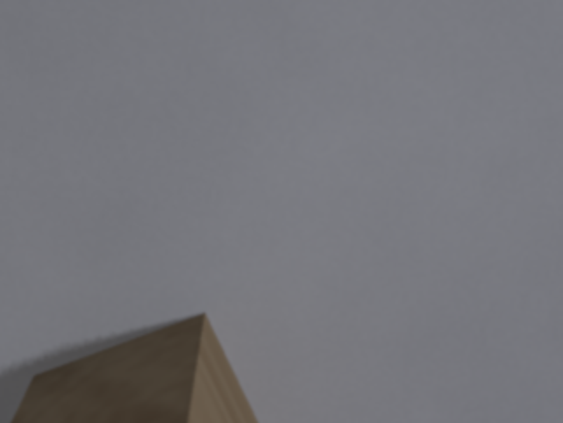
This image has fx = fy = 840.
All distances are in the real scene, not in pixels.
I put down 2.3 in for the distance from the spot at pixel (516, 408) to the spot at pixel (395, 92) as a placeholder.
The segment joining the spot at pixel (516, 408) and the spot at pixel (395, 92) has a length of 2 in.
